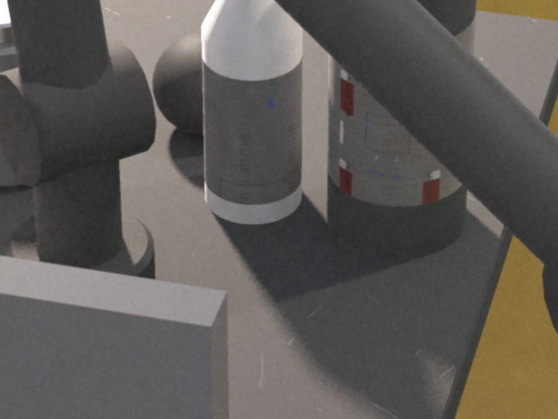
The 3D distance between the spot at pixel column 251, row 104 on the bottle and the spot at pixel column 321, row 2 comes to 0.24 meters.
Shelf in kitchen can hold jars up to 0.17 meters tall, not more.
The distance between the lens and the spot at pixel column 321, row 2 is 1.43 meters.
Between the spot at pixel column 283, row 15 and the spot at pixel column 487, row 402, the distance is 0.75 meters.
